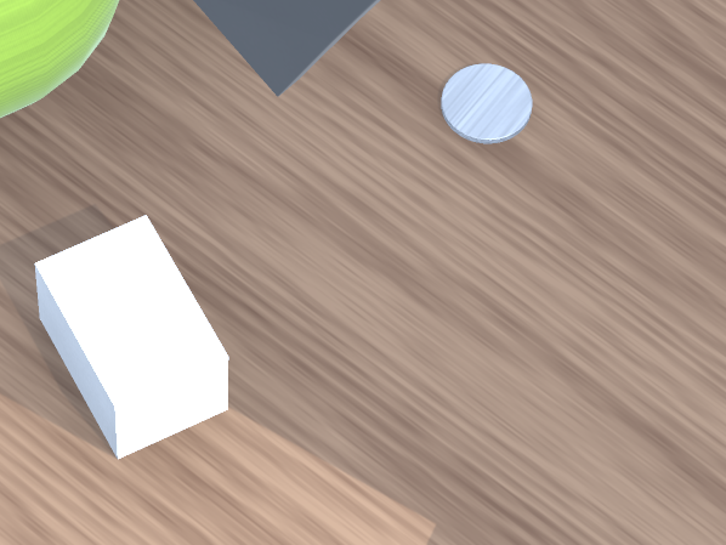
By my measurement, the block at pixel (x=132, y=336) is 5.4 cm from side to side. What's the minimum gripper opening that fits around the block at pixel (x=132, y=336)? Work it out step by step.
Actual size = 5.4 cm, as given
No estimate is needed, so the answer is 5.4 cm.
